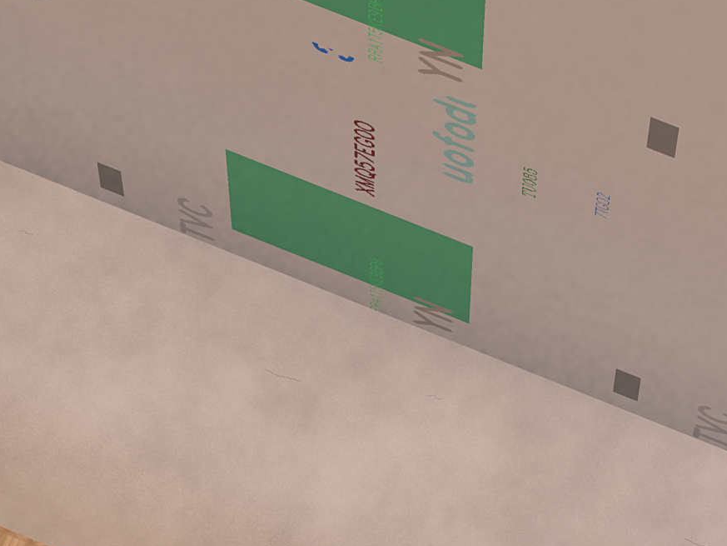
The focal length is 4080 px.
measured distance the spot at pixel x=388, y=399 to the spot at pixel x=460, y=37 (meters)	0.29
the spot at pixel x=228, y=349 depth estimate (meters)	1.75
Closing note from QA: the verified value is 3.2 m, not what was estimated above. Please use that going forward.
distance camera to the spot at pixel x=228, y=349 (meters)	3.2
